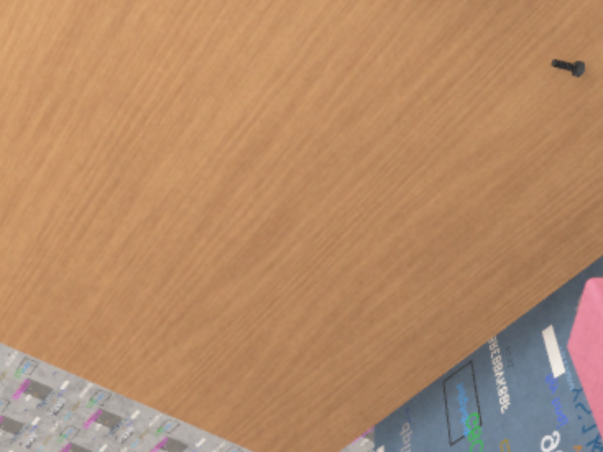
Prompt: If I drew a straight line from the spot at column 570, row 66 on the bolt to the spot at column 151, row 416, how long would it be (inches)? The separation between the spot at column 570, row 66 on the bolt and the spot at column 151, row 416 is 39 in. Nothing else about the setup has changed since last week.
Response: 39 in

